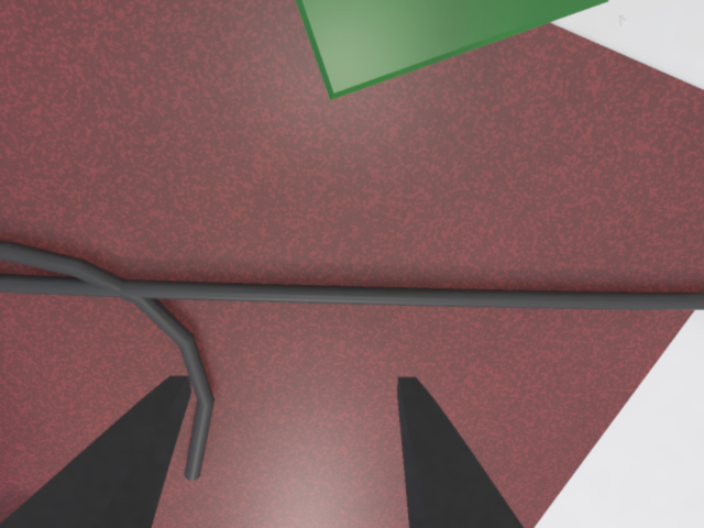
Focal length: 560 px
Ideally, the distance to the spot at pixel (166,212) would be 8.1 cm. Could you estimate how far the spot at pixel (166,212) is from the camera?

Approx. 18.1 cm

